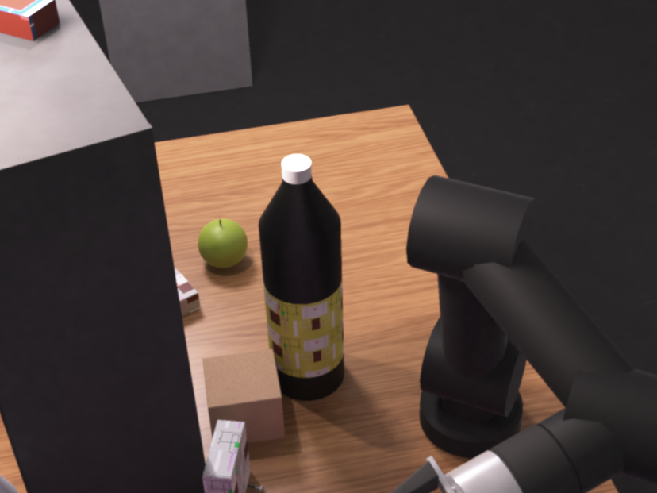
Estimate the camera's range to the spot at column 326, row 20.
roughly 3458 mm
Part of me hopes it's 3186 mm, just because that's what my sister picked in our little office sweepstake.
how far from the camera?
roughly 3458 mm
